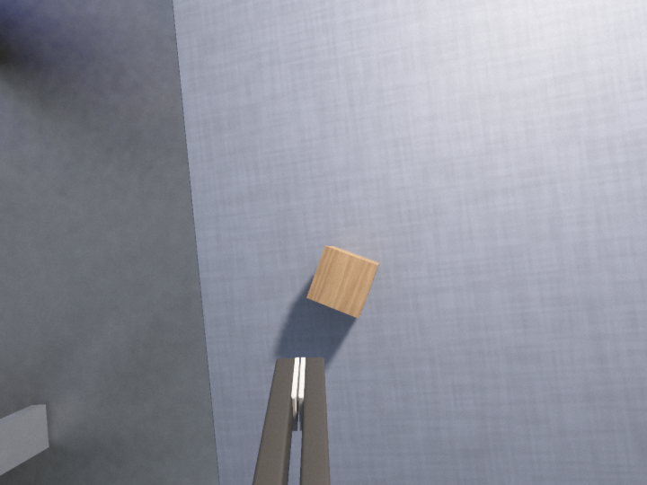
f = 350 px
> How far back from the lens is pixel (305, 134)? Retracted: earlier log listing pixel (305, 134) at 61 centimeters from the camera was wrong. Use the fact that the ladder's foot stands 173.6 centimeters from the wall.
About 36.1 centimeters.
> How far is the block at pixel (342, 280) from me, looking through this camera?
Approximately 30.3 centimeters.
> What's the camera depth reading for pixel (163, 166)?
130.2 centimeters, roughly.
